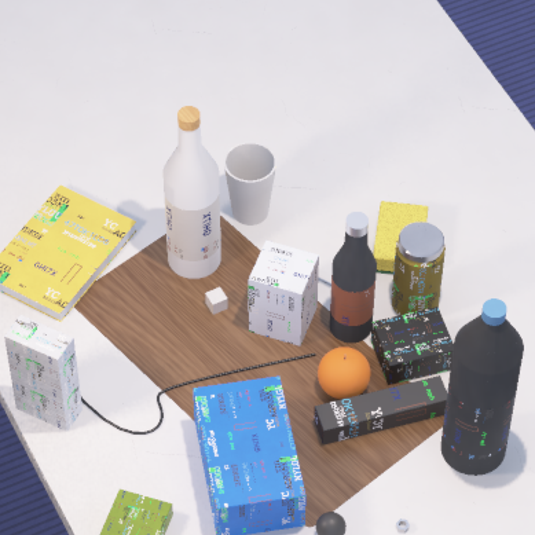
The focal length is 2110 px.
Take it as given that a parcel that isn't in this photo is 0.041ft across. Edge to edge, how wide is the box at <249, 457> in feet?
0.4ft
